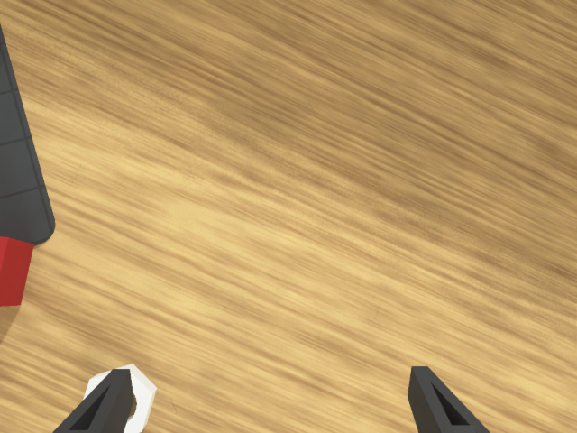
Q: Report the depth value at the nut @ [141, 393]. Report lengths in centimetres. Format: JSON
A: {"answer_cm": 24.3}
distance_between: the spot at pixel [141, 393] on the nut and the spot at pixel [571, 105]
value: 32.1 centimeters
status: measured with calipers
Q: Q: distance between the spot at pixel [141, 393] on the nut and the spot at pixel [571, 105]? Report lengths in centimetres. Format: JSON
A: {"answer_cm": 32.1}
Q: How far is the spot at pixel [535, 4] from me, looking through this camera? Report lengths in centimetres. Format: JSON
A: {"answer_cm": 33.2}
